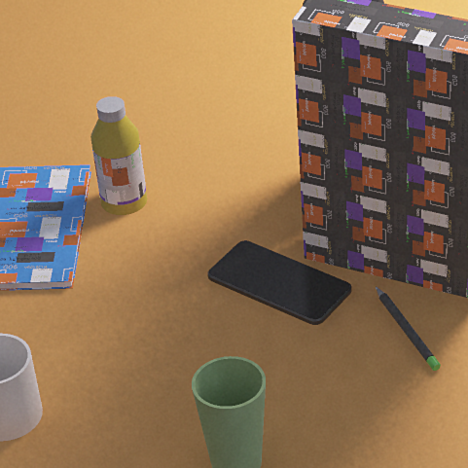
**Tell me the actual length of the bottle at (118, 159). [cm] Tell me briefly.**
It measures roughly 14 cm.

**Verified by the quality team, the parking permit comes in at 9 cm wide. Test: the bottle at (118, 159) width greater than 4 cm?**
Yes

